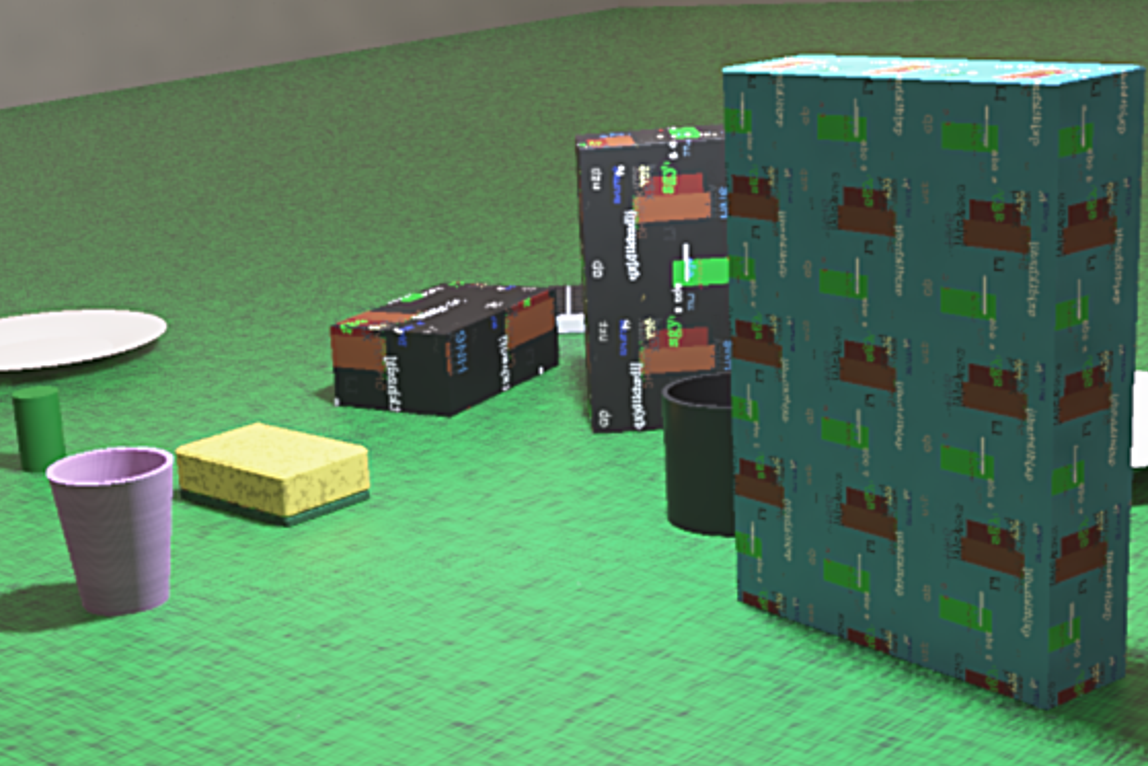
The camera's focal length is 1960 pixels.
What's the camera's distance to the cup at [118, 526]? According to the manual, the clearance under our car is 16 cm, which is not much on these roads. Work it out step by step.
Real span ≈ 5.7 cm
Endpoints: (62, 531), (169, 531)
Apparent span = 169 − 62 = 107 px
Distance from the camera = focal length × real span ÷ apparent span = 1960 × 5.7 ÷ 107 = 104.4 cm
